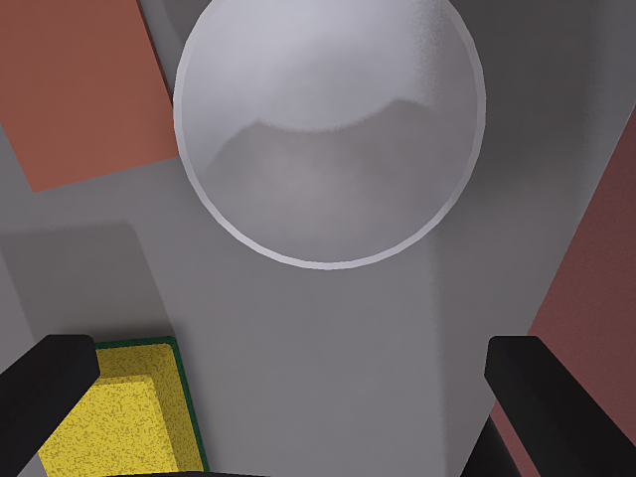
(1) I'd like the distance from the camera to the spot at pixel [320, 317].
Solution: I'd say 21 centimetres.
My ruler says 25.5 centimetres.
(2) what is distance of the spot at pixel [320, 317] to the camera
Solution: It's 25.5 centimetres away.
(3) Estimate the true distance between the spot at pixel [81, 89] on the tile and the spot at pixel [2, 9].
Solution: It comes to 4.8 centimetres.
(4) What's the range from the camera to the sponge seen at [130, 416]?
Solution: It's 22.9 centimetres away.
